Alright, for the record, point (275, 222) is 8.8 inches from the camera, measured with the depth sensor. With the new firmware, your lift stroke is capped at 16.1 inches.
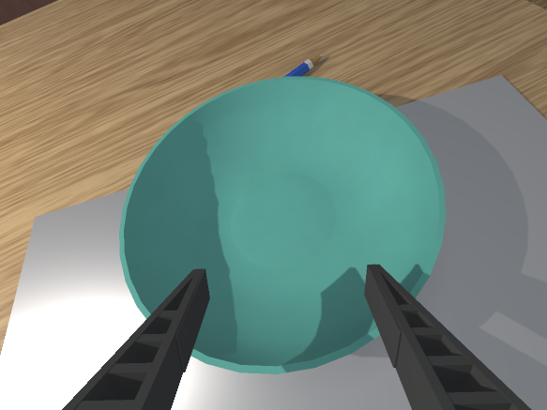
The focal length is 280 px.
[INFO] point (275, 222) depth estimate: 8.8 inches
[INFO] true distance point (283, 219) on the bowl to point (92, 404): 6.3 inches
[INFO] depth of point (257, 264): 8.3 inches
